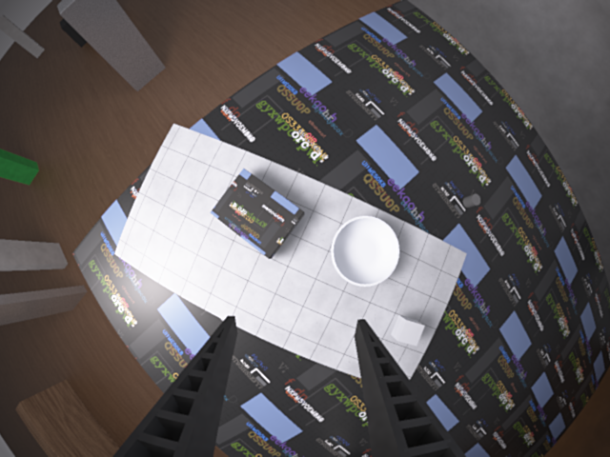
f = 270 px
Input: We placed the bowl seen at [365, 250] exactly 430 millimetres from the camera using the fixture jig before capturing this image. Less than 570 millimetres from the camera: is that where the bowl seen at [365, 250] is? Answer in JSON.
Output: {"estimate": true}
